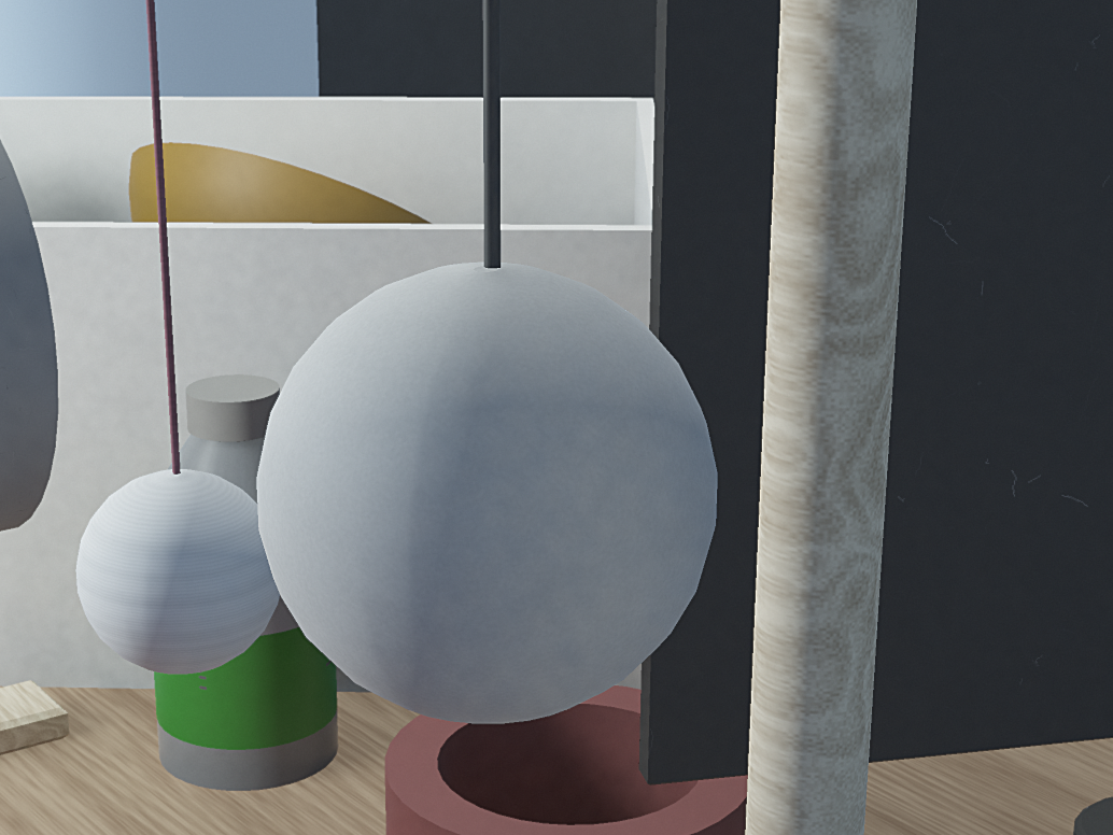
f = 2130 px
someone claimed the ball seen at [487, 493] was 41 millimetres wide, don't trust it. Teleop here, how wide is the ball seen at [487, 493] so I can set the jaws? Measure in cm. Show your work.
Distance ≈ 29.8 cm
Endpoints: (325, 330), (649, 654)
Apparent size = sqrt((649 - 325)^2 + (654 - 330)^2) = 458 px
Physical size = distance * apparent size / focal length = 29.8 * 458 / 2130 = 6.4 cm
